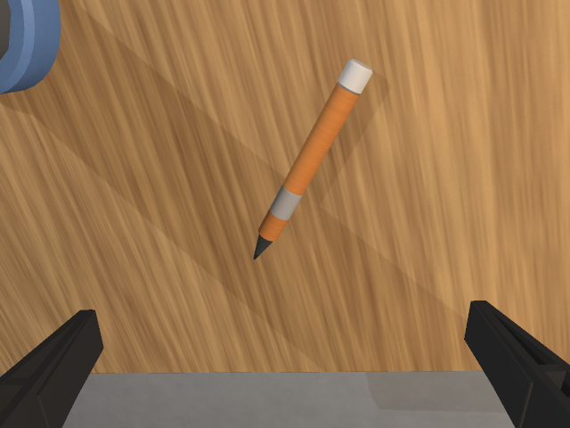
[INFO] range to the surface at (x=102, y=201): 25.6 cm
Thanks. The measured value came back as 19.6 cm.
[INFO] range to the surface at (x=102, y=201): 19.6 cm
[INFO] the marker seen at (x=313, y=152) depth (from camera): 15 cm
